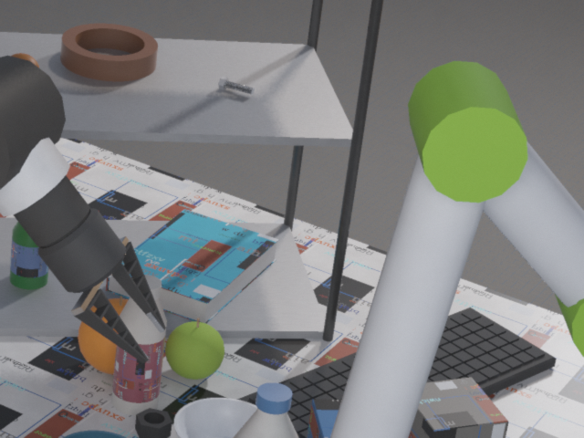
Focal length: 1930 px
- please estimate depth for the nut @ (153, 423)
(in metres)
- 1.93 m.
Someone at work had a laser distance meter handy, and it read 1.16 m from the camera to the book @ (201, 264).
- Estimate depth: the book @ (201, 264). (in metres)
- 1.16 m.
